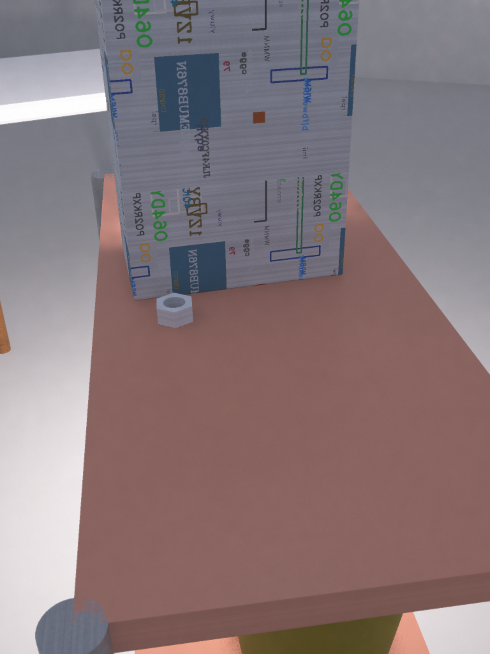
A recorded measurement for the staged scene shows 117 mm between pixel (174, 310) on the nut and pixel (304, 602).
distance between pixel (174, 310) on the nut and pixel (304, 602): 117 mm
